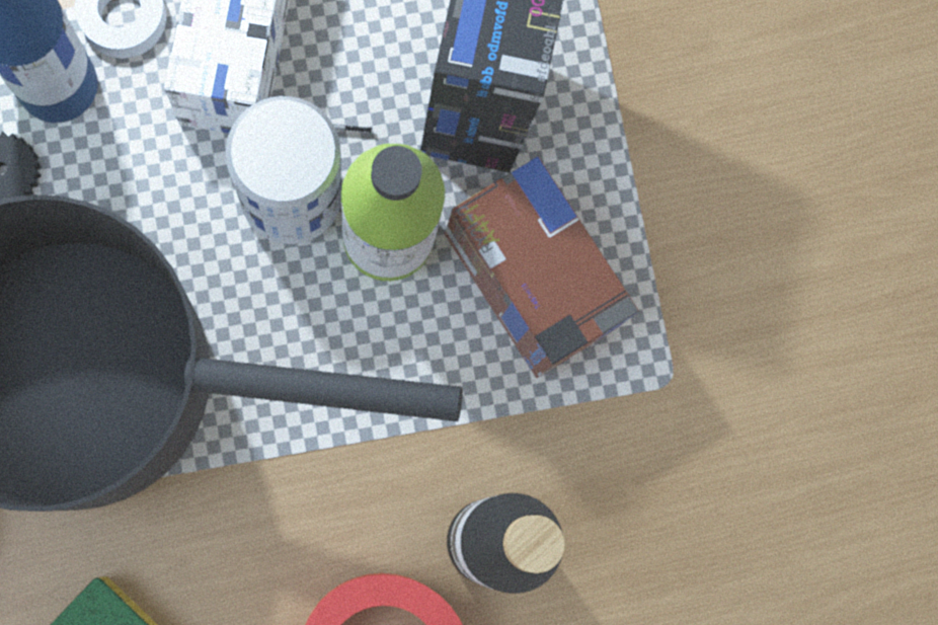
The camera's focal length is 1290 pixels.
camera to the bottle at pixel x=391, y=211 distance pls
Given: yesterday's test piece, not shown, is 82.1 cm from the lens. 78.6 cm.
